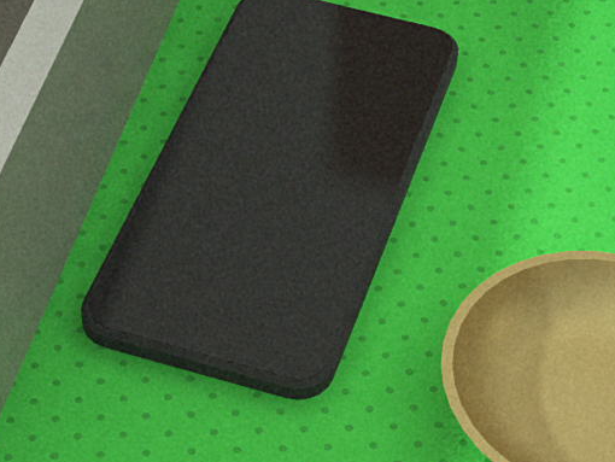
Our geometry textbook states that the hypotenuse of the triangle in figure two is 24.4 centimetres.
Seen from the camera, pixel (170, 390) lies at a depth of 53.5 centimetres.
